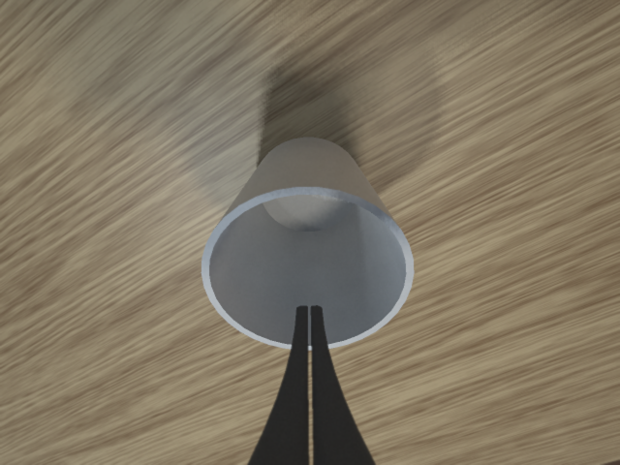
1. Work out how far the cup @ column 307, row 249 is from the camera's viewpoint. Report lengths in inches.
9
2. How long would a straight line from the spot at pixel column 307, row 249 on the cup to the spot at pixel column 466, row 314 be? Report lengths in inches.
5
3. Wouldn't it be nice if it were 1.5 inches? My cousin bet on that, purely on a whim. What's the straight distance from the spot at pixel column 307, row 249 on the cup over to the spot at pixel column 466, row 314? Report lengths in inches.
5
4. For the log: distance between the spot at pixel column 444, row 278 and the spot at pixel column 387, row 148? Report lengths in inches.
3.9
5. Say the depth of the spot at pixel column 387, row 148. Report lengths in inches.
8.4
